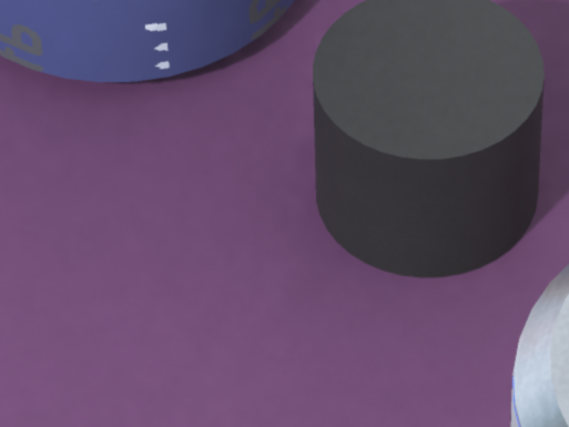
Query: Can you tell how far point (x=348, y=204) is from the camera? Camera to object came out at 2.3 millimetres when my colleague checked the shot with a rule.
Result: It looks closer to 559 millimetres, so I'd double-check that 2.3 millimetres.
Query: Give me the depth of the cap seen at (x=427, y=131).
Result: Approximately 545 millimetres.
